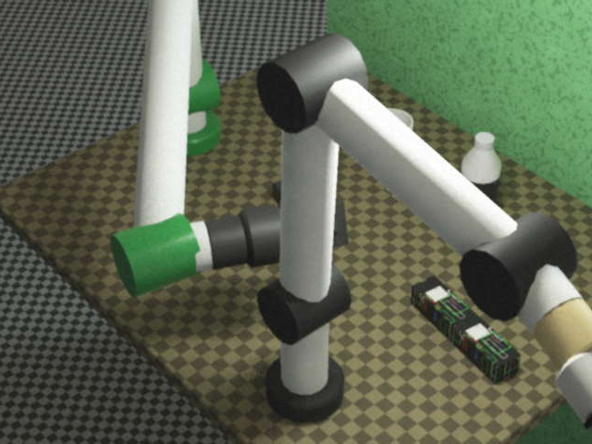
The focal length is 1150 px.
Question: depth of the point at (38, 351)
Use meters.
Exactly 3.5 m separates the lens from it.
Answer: 3.5

